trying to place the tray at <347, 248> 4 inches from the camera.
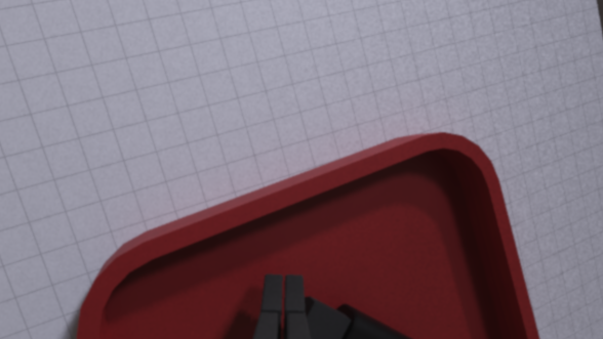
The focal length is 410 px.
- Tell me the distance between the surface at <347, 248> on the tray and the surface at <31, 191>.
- Around 3.8 inches
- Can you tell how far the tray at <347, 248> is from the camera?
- Around 5.5 inches
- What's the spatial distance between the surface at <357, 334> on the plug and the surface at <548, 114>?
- Around 4.8 inches
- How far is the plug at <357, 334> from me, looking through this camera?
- Around 4.9 inches
